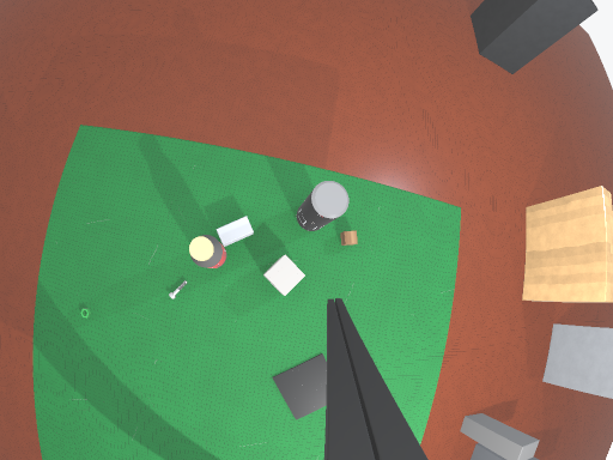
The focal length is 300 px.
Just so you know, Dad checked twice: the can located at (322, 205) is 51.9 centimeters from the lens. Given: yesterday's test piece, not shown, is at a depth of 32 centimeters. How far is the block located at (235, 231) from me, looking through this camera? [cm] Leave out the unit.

61.3

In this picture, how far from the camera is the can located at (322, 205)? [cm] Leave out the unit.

51.9

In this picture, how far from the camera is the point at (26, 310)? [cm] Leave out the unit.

116.1

